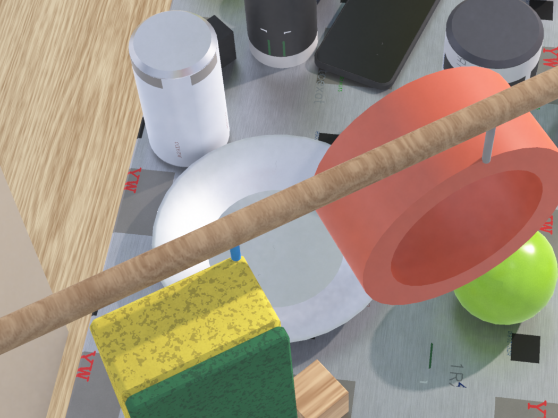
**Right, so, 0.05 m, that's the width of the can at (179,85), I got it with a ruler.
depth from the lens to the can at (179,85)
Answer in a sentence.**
That's 0.717 m.

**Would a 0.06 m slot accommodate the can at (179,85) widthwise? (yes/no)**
Yes

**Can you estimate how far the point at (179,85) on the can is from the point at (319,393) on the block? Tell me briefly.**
0.192 m

